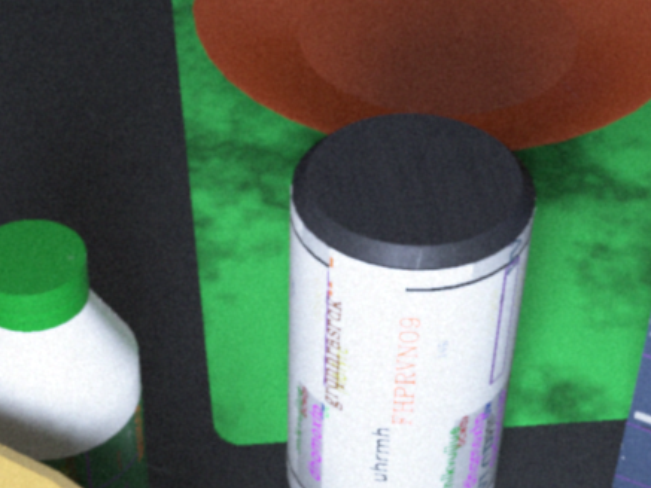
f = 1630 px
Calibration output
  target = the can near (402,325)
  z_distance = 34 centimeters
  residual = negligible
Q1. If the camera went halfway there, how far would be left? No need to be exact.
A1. That comes to 17 centimeters.

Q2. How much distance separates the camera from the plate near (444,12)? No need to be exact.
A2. The camera is 57 centimeters from the plate near (444,12).

